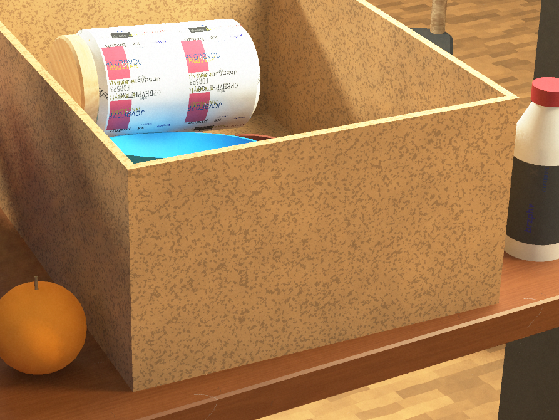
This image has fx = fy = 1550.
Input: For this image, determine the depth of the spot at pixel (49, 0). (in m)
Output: 1.351
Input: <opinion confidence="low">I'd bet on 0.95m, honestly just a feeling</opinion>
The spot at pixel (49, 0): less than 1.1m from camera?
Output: no
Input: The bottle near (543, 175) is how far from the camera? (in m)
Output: 1.219
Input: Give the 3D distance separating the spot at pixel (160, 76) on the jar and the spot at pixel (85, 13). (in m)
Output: 0.198
